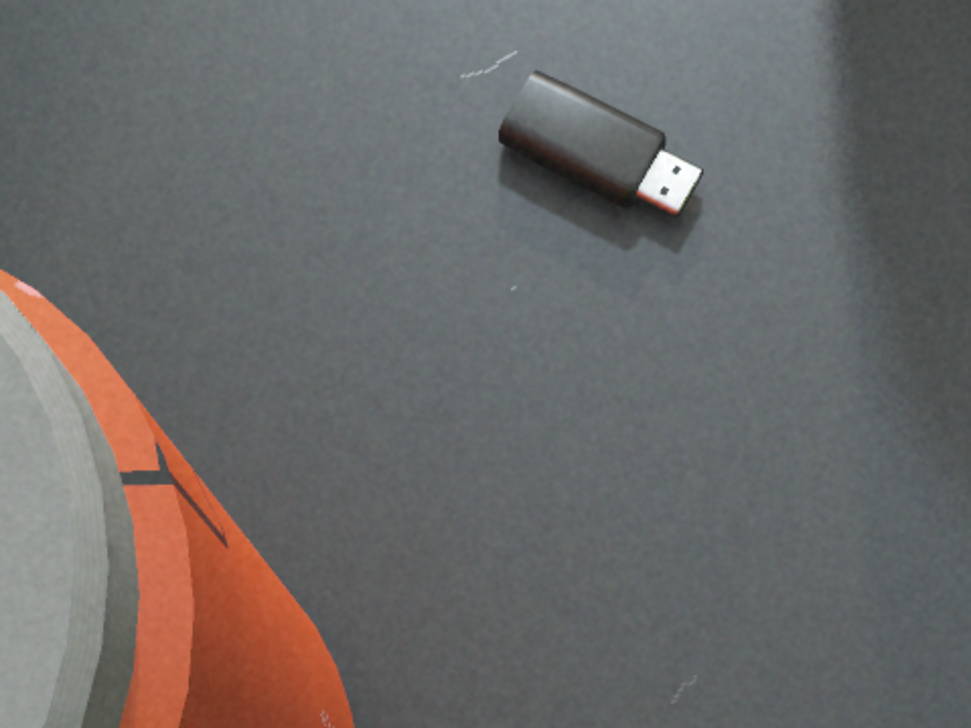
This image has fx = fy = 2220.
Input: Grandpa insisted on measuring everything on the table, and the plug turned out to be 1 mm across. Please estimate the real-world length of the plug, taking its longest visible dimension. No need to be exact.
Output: 3 cm
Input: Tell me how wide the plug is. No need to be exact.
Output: That 1 mm doesn't fit this picture. I'd estimate 1 cm.
